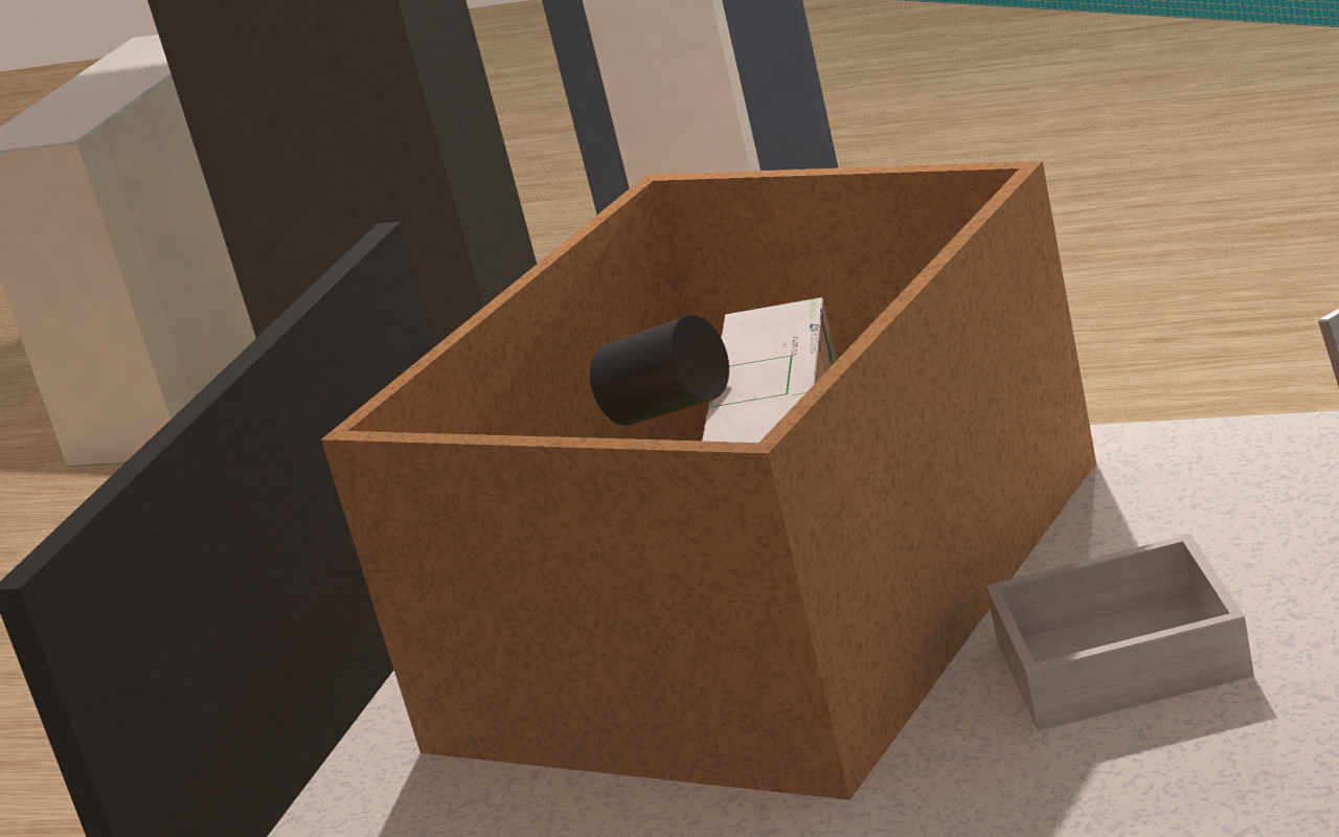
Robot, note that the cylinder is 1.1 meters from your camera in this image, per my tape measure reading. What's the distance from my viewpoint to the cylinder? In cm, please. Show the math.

Distance from the camera = 110.0 cm, as given
There's nothing to calculate: the depth is 110.0 cm.
